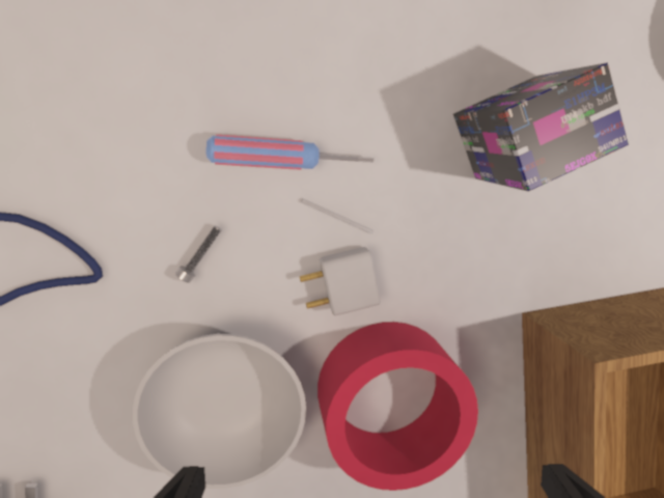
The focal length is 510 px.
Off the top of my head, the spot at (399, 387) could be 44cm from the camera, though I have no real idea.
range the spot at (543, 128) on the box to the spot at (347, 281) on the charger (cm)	14.6
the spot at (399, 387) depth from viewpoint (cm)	37.4
